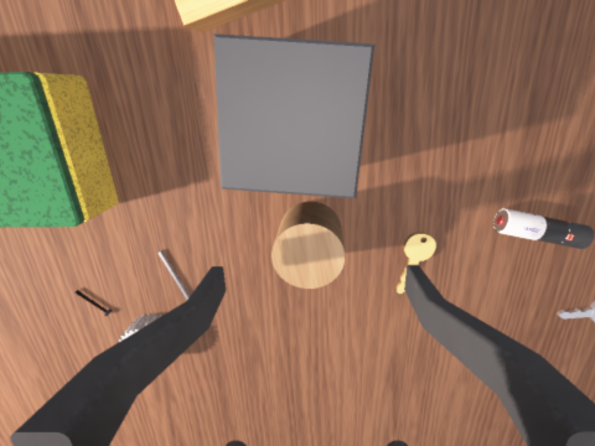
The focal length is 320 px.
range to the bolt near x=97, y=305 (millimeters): 232
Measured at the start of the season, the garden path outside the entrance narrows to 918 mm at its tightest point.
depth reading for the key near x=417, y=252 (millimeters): 195
